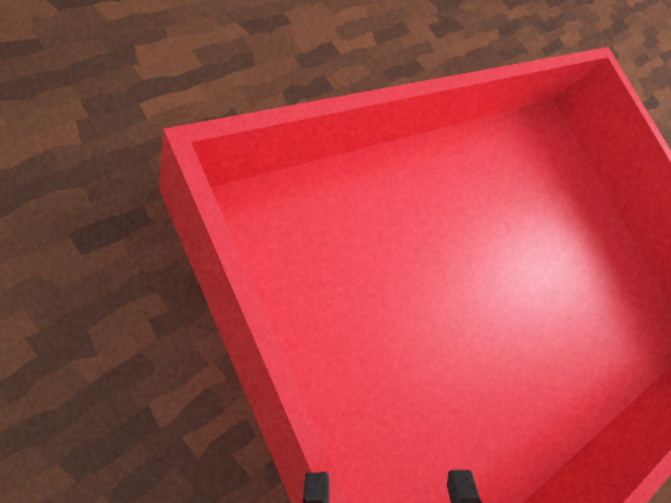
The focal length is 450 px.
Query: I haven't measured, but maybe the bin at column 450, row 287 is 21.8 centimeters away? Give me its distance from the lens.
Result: about 26.3 centimeters
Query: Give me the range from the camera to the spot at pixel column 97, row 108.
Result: about 22 centimeters
